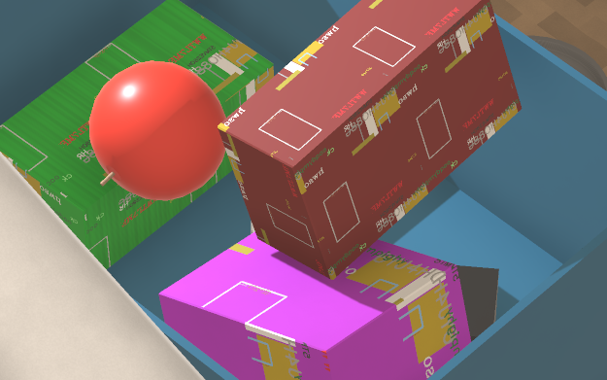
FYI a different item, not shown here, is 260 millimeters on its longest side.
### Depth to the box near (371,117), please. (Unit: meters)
2.49

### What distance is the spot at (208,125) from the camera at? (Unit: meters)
2.59

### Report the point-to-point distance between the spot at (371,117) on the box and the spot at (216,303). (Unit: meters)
0.14

